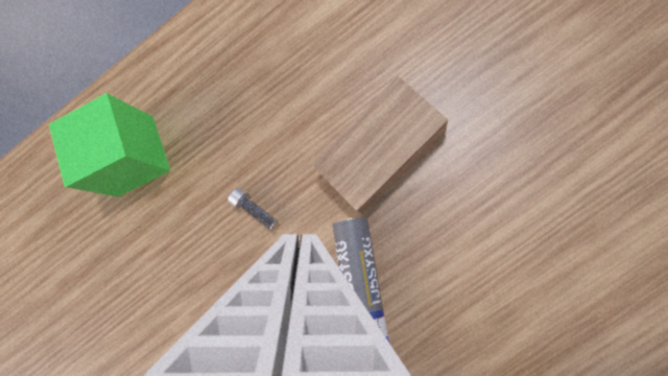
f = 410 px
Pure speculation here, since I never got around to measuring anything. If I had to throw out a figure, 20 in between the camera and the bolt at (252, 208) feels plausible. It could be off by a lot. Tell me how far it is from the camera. Around 10 in
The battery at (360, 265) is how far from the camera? Around 8.8 in
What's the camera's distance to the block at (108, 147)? Around 9.5 in
